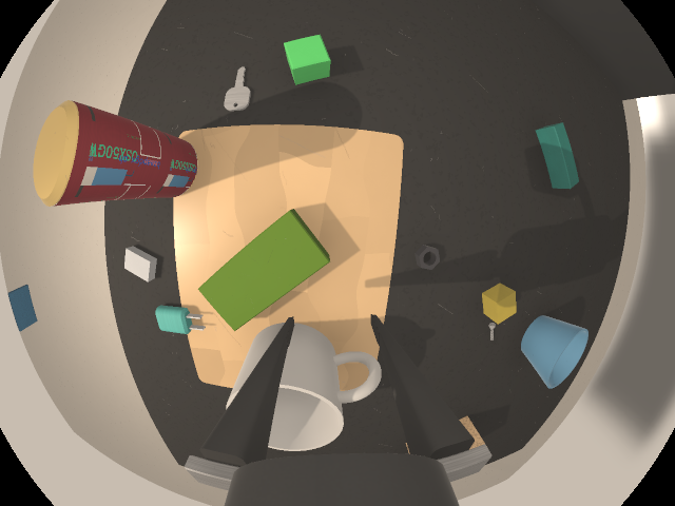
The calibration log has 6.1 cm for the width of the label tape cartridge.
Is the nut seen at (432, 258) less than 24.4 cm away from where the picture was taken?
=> yes
